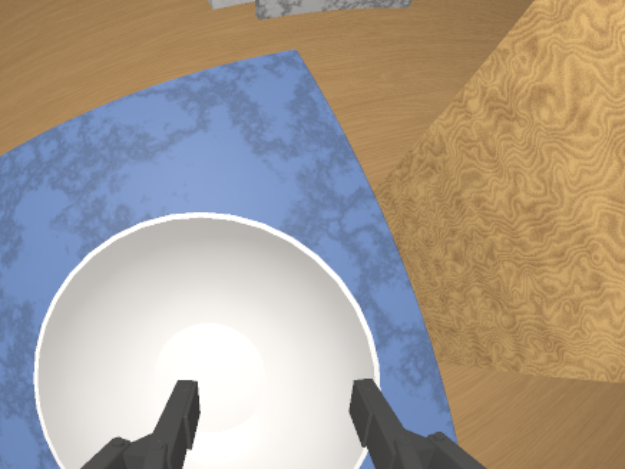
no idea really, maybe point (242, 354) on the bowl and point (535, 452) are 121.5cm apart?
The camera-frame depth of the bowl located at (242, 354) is 22cm.
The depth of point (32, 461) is 16.3cm.
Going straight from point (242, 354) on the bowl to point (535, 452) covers 162.3cm.
